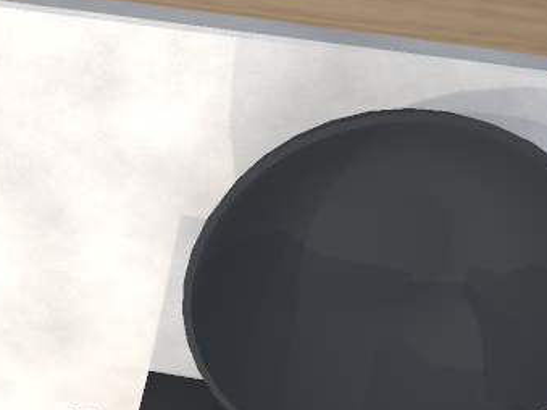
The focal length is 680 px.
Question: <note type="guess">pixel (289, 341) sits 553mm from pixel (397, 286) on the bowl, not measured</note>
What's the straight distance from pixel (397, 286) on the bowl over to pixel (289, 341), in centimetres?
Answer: about 5.1 cm

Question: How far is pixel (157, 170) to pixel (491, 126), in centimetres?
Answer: about 12.9 cm

